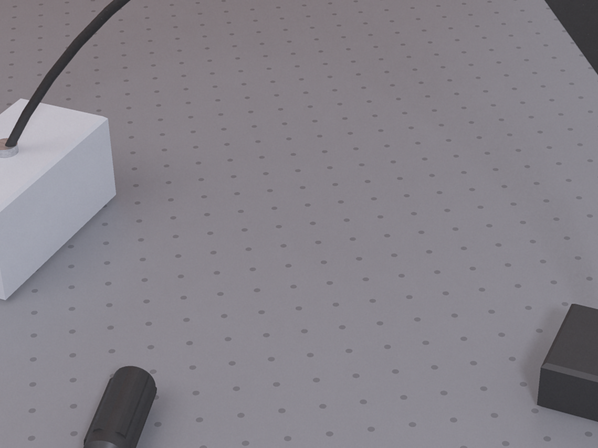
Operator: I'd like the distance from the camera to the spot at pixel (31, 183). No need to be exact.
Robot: 73 centimetres
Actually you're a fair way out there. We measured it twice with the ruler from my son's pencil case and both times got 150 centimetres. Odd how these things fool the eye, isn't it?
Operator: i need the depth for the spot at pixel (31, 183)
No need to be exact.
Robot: 150 centimetres
